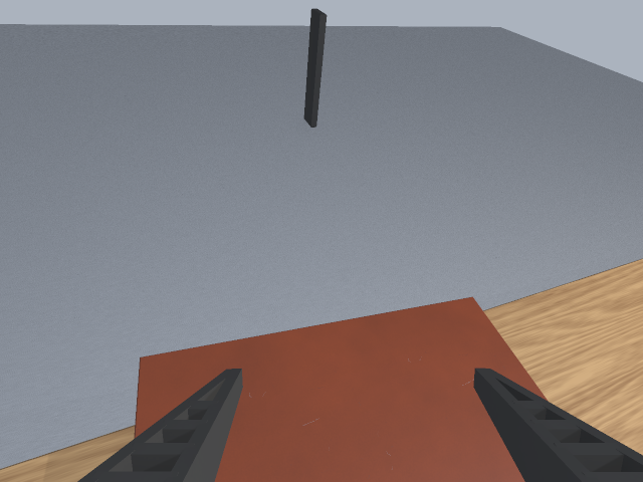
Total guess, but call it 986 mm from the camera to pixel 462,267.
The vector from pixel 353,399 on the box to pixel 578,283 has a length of 385 mm.
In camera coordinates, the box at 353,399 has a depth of 232 mm.
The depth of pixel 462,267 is 1526 mm.
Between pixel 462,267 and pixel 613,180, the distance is 1393 mm.
